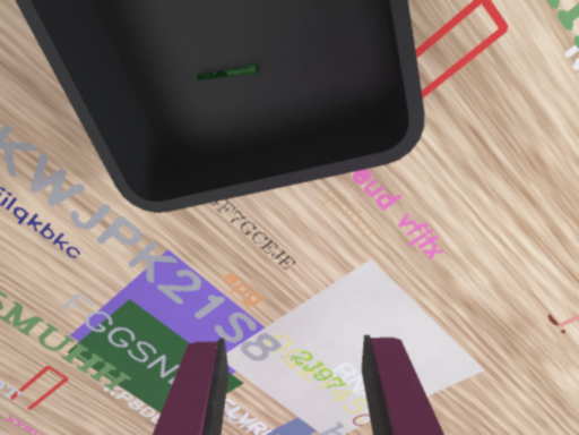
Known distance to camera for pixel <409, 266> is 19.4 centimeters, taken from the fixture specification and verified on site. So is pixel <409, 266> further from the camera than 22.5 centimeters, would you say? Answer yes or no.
no
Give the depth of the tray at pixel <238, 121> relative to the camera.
16.5 centimeters
